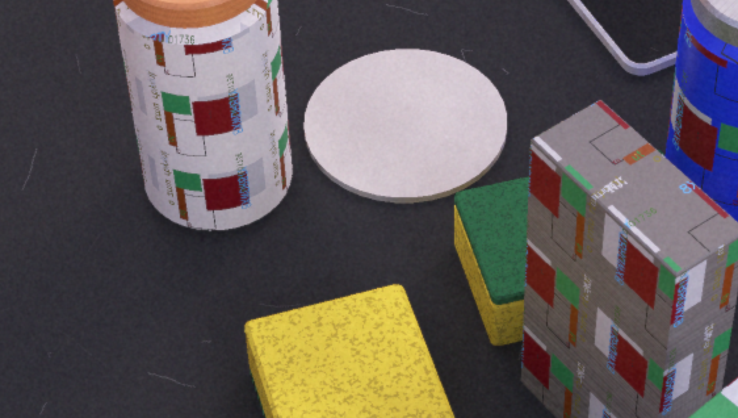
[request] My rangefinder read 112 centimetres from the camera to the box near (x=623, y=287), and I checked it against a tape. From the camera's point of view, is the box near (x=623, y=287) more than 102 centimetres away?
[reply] yep
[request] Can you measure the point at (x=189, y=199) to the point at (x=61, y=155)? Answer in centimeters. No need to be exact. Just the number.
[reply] 12
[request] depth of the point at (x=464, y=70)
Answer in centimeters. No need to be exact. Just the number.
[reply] 146
